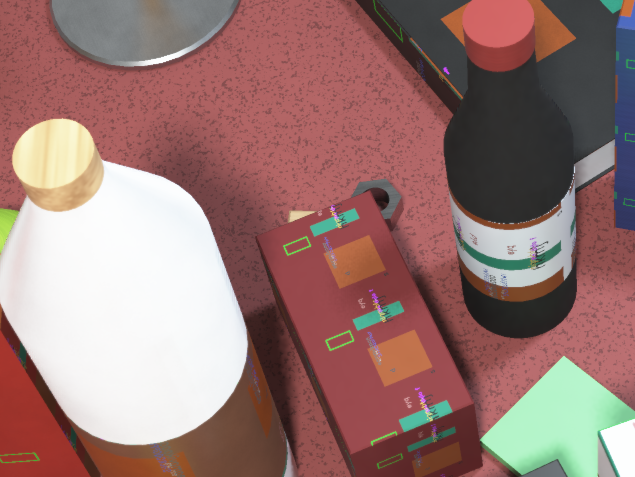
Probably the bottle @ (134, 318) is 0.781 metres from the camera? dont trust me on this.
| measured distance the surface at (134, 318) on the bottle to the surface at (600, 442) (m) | 0.189 |
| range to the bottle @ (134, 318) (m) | 0.673 |
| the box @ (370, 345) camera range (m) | 0.846 |
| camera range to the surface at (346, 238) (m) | 0.878 |
